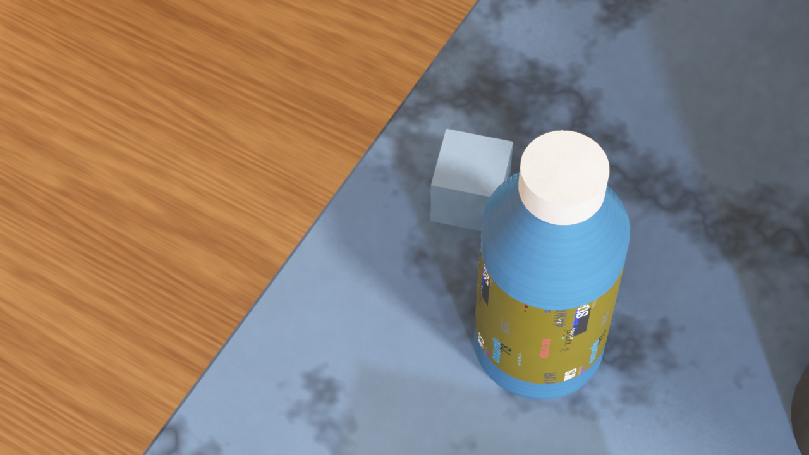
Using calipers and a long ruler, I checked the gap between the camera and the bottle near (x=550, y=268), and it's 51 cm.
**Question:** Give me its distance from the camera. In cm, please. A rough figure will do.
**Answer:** 51 cm.

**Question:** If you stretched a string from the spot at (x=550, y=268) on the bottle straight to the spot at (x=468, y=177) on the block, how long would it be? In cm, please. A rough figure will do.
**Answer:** 11 cm.

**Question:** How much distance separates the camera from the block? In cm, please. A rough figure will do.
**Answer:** 61 cm.

